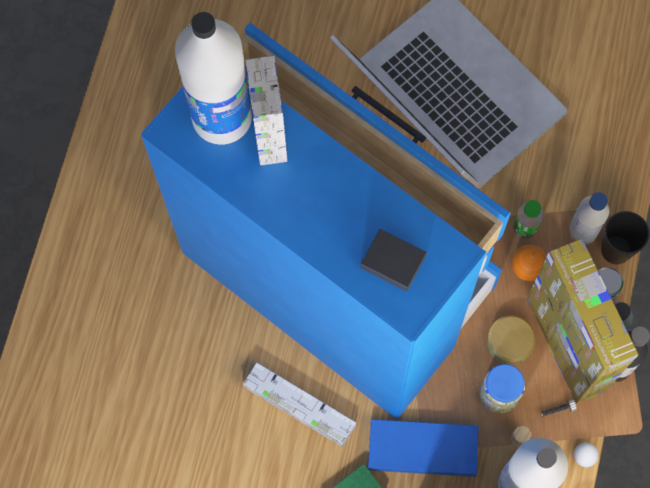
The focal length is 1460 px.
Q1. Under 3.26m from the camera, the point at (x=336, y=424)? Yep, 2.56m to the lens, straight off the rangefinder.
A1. yes

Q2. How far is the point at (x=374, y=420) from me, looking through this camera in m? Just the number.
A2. 2.57

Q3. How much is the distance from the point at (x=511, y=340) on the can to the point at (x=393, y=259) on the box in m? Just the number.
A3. 0.63

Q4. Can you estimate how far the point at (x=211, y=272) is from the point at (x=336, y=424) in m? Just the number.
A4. 0.36

